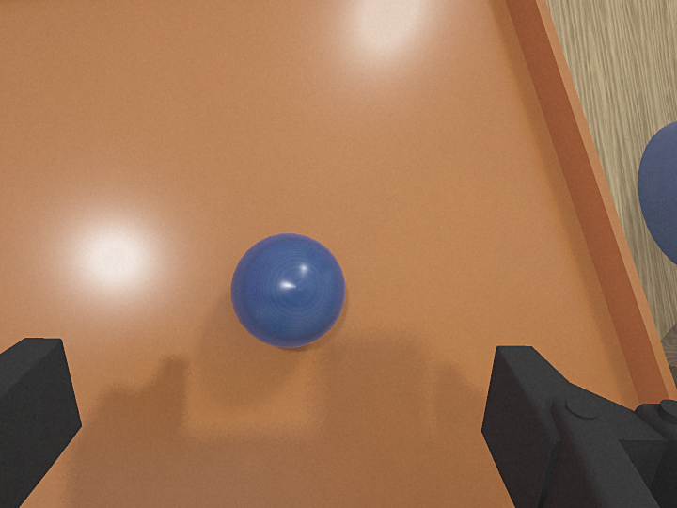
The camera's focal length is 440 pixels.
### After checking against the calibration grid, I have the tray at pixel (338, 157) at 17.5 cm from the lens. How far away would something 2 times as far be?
It works out to 35 cm.

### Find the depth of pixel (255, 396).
15.6 cm from the camera.

